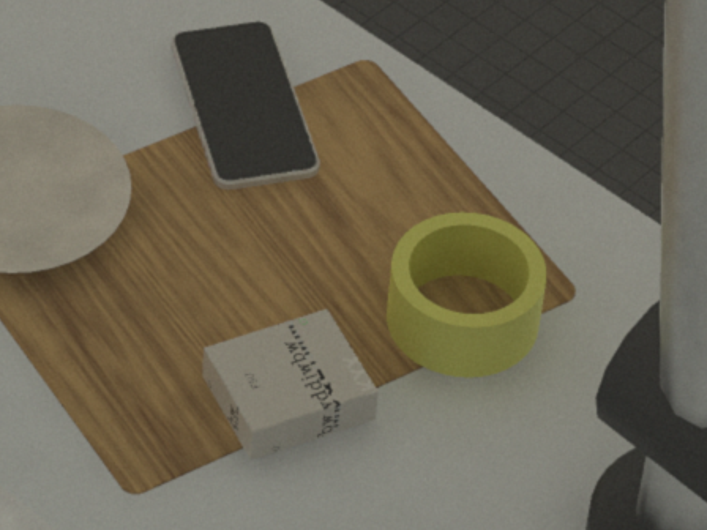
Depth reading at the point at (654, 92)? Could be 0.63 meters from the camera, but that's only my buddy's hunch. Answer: about 3.24 meters
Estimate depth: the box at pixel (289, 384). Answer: about 1.97 meters
